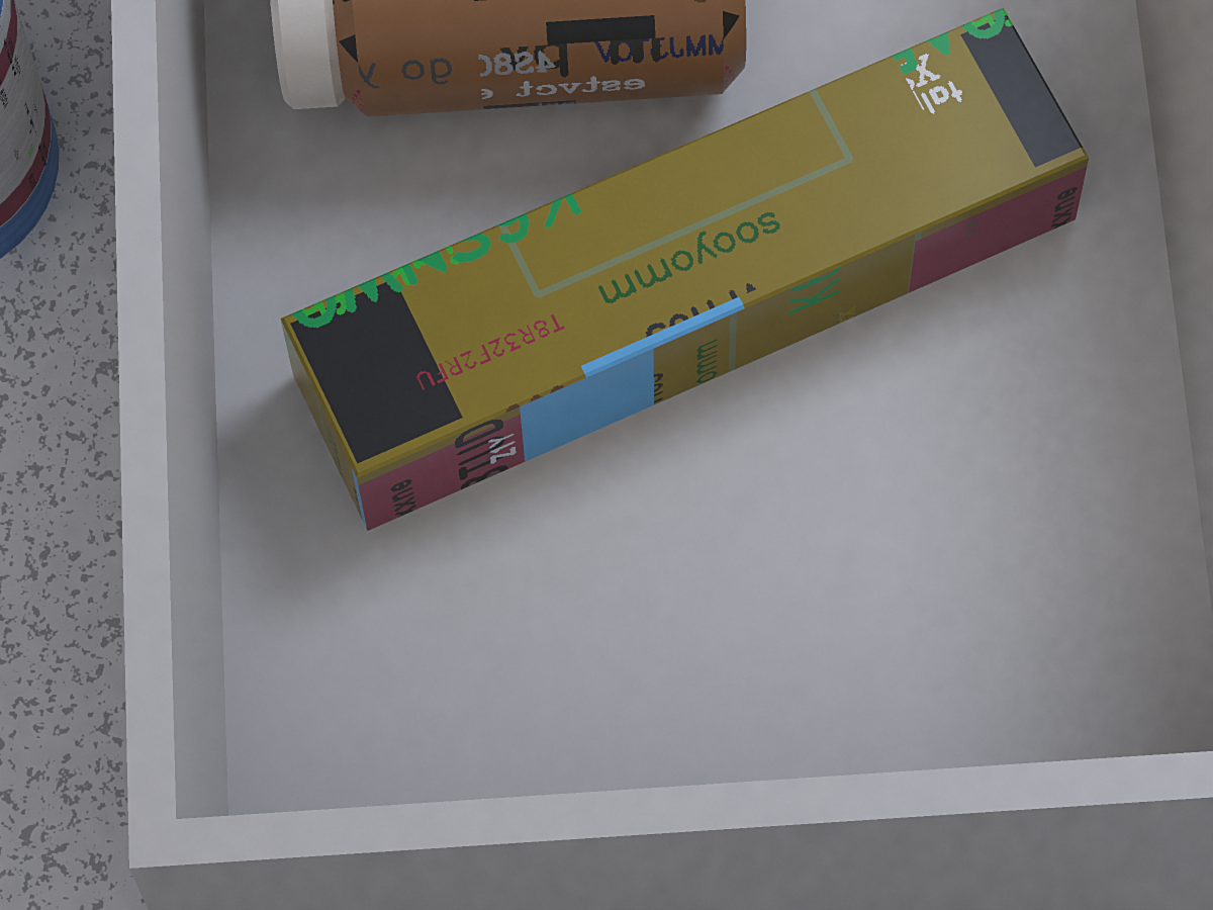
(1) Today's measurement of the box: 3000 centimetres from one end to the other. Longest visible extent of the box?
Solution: About 19.7 centimetres, going by the photo. Is 3000 centimetres a typo?
